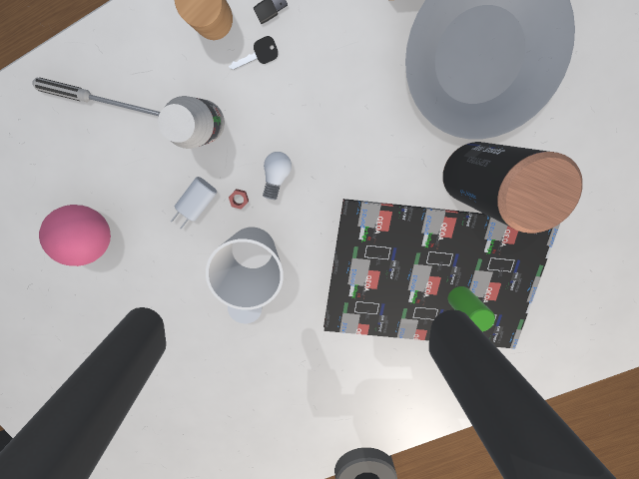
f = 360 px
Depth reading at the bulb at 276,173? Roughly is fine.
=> about 37 centimetres
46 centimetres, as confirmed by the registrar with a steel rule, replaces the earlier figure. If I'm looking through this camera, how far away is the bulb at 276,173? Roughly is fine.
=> 46 centimetres
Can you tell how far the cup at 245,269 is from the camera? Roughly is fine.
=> about 52 centimetres
